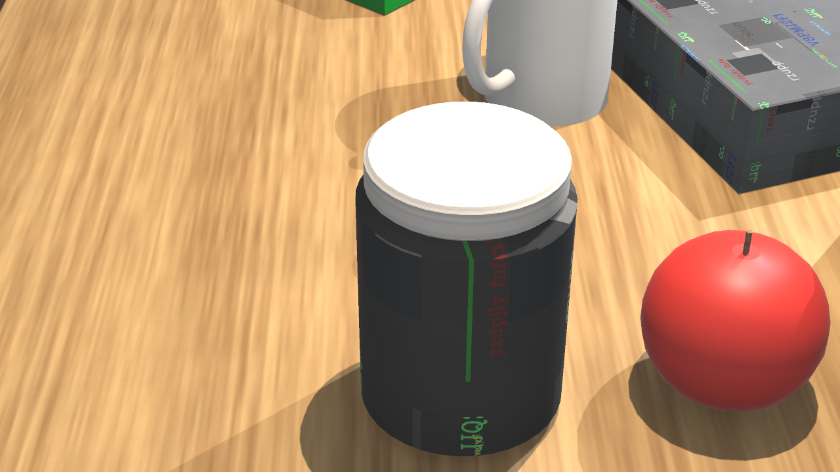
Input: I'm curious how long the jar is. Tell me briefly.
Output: The longest visible dimension of the jar is 0.143 m.
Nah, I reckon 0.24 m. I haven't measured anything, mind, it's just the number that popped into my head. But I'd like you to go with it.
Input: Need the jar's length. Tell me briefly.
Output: The span of the jar along its longest direction is 0.143 m.
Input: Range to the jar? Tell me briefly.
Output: Measured from the camera, the jar is 0.507 m away.
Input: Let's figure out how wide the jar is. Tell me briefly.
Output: For the jar, the width is 0.083 m.
